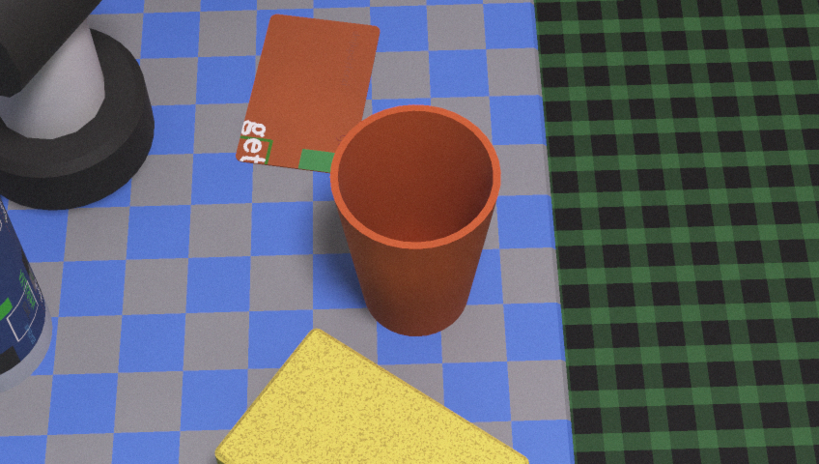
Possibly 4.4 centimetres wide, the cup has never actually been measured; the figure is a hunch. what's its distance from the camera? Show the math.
True span ≈ 6.1 cm
Edge pixels: (347, 240), (498, 194)
Span in pixels = √((498 - 347)² + (240 - 194)²) = 158 px
Focal length ≈ 1570 px
Depth = focal length · true span / span in pixels = 1570 · 6.1 / 158 = 60.6 cm
